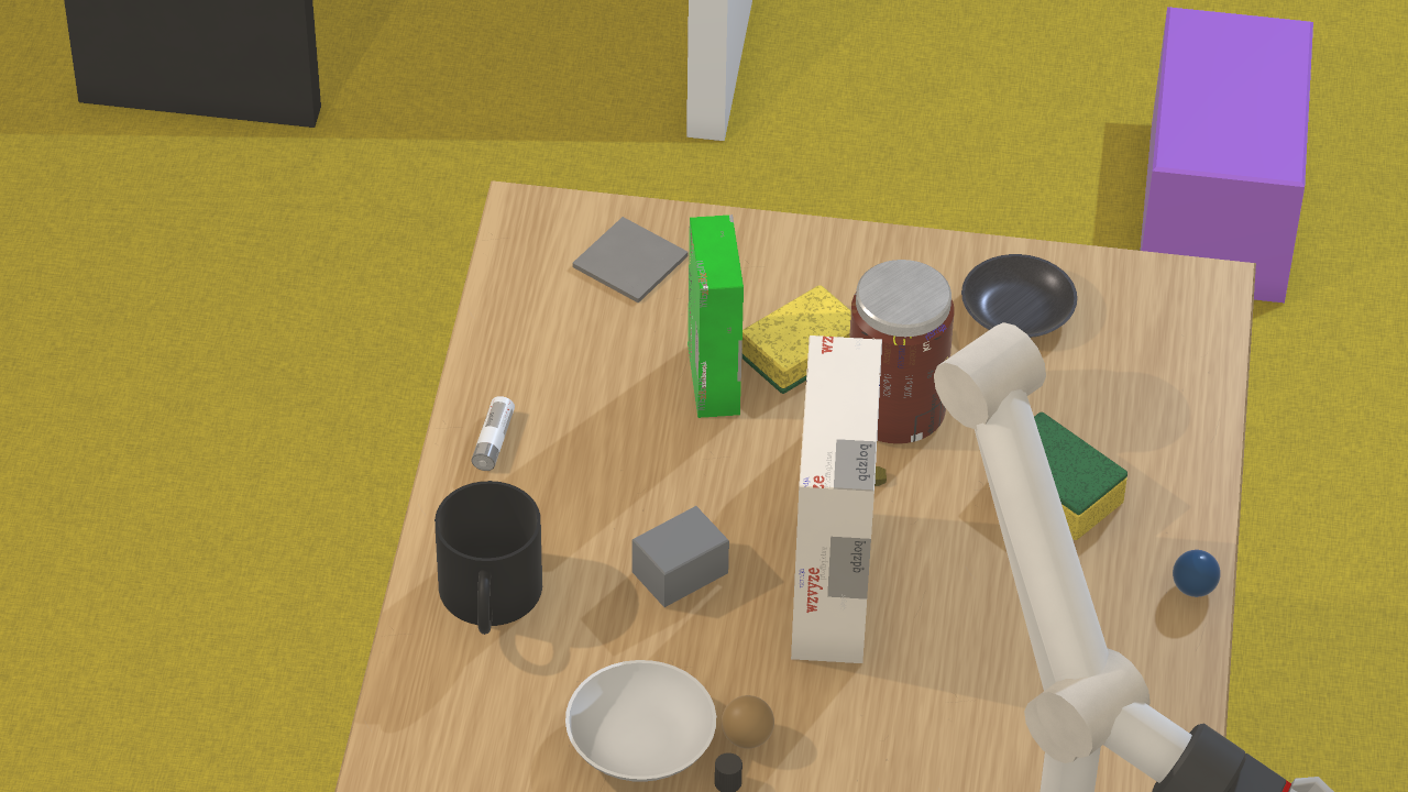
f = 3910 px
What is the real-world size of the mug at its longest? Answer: It's about 0.12 m long.
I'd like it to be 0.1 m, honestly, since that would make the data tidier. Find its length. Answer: I'd say 0.12 m.
